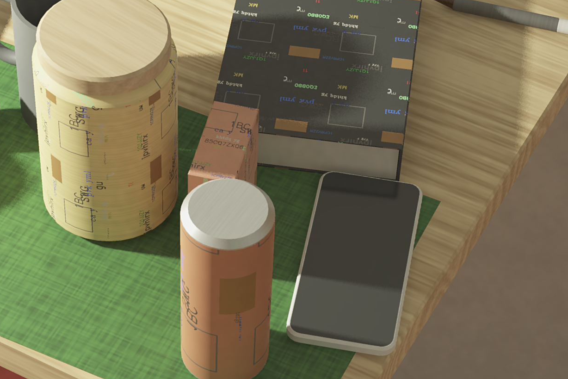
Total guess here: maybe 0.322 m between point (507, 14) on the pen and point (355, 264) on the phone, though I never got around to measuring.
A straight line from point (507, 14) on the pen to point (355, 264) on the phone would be 0.263 m long.
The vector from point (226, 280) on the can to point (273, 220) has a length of 0.043 m.
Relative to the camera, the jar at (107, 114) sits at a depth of 1.148 m.
